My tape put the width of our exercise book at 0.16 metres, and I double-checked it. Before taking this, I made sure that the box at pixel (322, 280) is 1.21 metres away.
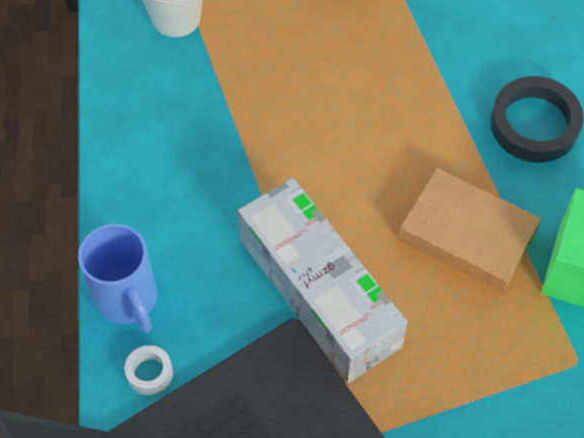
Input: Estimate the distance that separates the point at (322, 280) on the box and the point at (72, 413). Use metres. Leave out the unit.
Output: 1.07
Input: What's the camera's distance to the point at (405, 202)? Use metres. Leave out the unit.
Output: 1.33
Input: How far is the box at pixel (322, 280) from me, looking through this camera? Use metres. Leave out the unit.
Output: 1.21
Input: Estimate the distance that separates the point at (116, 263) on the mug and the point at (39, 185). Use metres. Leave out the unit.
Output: 1.14
